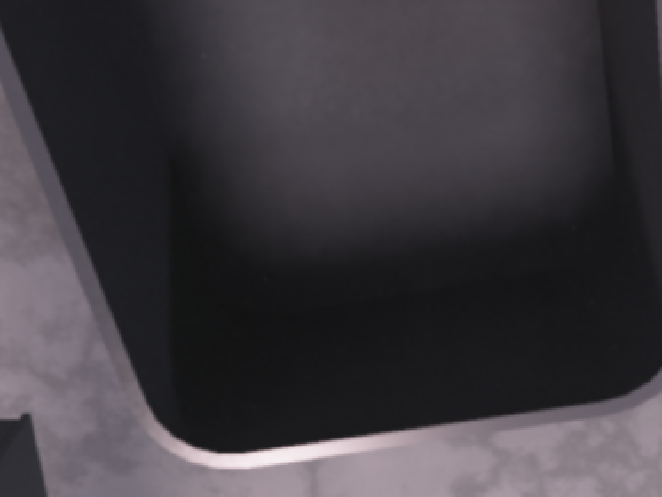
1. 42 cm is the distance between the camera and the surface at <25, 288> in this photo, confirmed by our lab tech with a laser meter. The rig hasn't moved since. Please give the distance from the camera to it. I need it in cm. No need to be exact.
42
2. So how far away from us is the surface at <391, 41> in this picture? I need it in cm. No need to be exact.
35
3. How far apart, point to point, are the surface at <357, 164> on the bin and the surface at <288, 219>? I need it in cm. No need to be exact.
4
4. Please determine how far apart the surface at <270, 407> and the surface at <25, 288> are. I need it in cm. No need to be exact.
15
